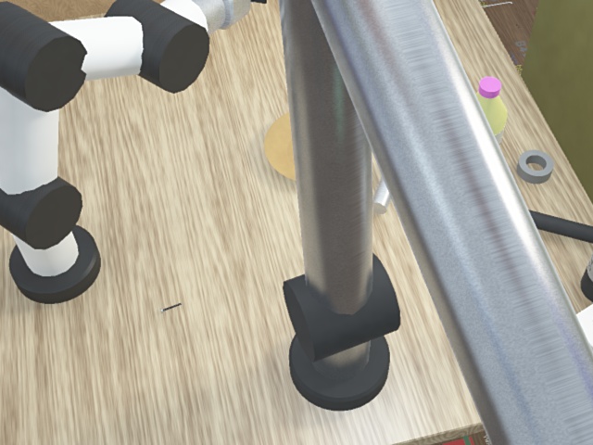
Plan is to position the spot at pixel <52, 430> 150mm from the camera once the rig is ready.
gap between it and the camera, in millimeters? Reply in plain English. Measured from the camera, the spot at pixel <52, 430> is 1090mm away.
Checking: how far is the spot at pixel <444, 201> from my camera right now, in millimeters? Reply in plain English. The range from the camera to the spot at pixel <444, 201> is 511mm.
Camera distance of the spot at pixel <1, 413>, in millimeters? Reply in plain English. The depth of the spot at pixel <1, 413> is 1106mm.
